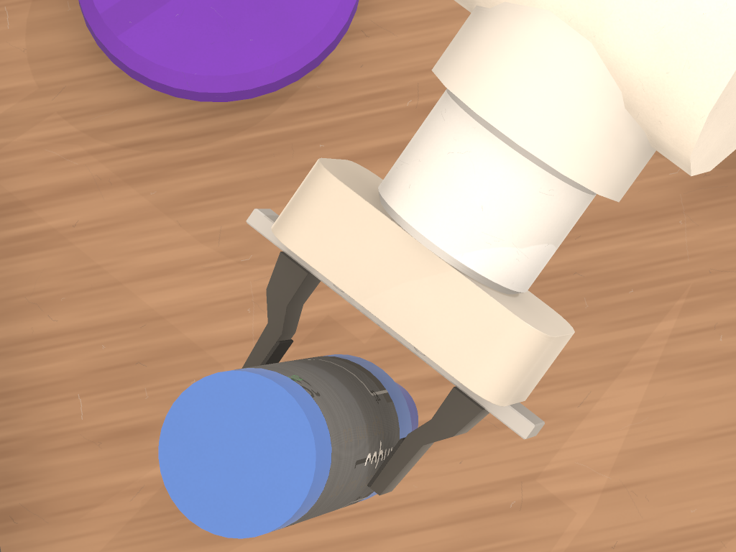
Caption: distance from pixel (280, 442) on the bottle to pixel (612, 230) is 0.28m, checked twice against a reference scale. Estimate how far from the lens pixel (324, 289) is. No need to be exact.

1.04m.

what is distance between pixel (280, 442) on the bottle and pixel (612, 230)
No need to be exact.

0.28m.

